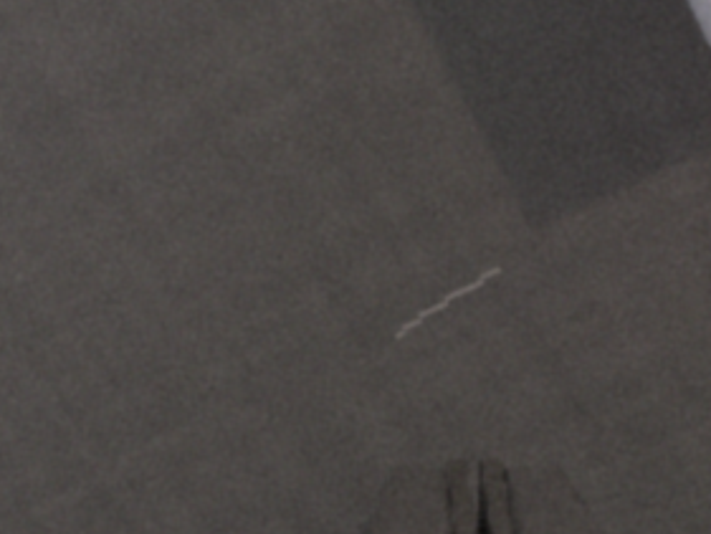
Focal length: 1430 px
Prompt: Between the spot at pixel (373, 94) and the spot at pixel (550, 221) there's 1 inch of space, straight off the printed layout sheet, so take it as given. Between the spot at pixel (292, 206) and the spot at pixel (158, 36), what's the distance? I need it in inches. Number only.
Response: 1

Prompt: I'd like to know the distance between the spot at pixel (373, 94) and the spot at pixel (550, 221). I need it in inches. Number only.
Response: 1

